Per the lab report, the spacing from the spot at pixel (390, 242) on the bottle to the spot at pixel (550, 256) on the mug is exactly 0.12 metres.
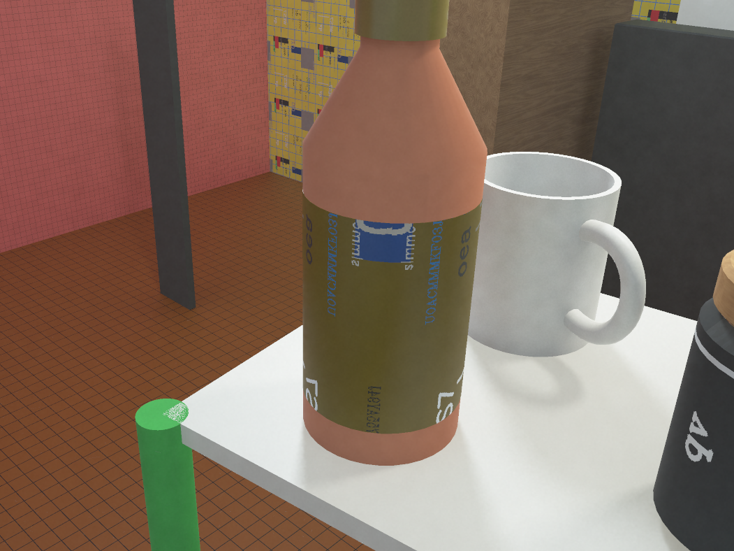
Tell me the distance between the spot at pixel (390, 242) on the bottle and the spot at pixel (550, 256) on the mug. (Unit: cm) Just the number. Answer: 12
